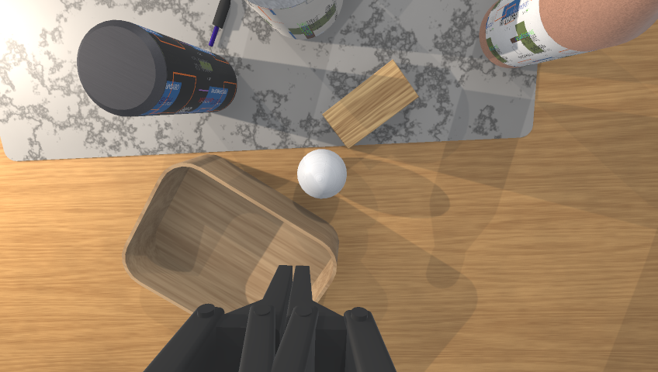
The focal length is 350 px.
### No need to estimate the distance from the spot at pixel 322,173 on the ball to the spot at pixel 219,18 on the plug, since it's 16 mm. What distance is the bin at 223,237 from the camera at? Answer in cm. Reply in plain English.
About 35.9 centimeters.

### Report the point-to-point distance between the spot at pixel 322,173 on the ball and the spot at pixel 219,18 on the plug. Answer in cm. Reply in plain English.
Roughly 16.3 centimeters. The 16 mm figure must have the wrong number or unit.

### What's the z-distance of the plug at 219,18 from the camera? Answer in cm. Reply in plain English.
That's 30.5 centimeters.

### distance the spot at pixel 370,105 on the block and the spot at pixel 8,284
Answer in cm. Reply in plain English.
About 44.4 centimeters apart.

